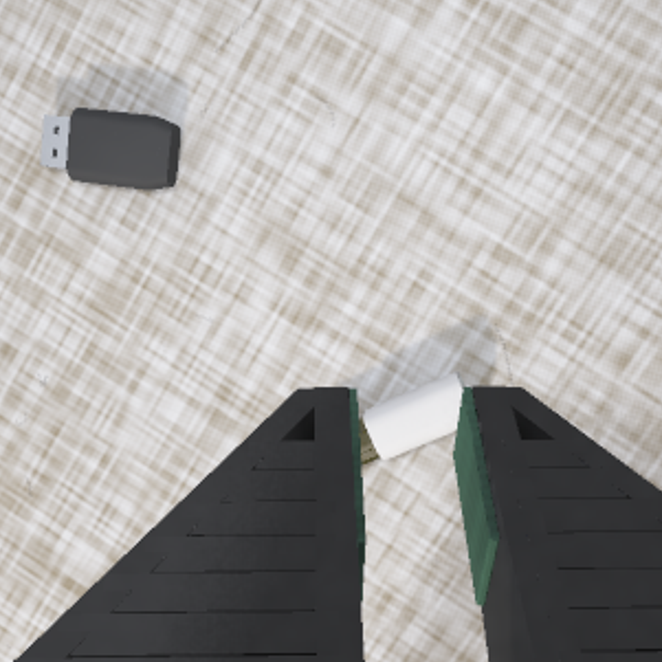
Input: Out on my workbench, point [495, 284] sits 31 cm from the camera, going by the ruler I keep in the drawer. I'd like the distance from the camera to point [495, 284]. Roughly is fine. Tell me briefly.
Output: Relative to the camera, point [495, 284] sits at a depth of 31 cm.
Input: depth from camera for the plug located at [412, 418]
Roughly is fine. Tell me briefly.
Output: Seen from the camera, the plug located at [412, 418] lies at a depth of 30 cm.
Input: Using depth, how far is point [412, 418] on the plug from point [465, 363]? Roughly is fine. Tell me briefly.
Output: Straight-line distance, point [412, 418] on the plug to point [465, 363]: 3 cm.
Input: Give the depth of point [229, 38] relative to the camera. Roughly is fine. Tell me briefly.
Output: Relative to the camera, point [229, 38] sits at a depth of 32 cm.
